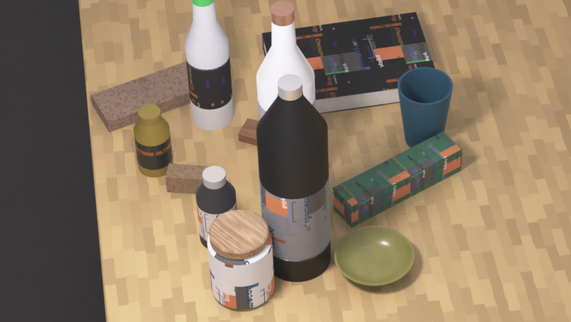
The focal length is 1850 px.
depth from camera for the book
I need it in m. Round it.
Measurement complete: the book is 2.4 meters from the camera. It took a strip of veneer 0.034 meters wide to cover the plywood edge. 2.4
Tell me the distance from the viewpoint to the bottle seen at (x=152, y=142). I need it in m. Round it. 2.3
